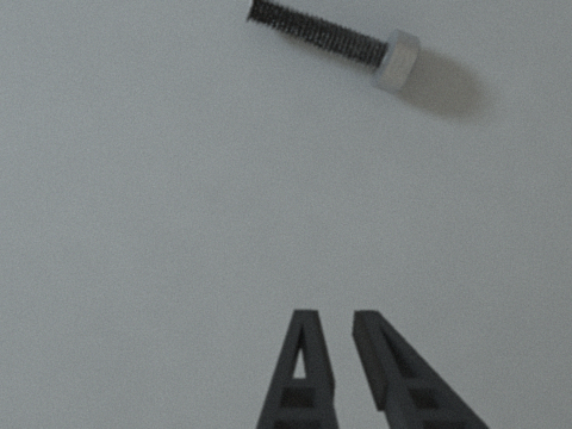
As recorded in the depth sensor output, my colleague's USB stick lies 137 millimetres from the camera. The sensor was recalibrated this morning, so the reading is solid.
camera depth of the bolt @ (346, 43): 194 millimetres
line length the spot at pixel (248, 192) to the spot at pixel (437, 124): 86 millimetres
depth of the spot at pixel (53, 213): 224 millimetres
